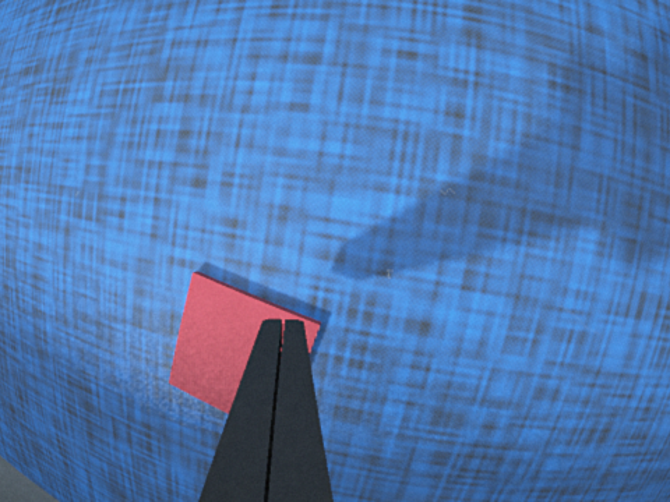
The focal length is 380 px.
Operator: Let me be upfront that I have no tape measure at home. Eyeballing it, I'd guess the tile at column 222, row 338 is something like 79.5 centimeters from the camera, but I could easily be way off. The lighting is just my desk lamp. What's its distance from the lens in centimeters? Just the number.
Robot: 15.6
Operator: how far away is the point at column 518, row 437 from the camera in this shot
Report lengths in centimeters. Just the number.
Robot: 14.4
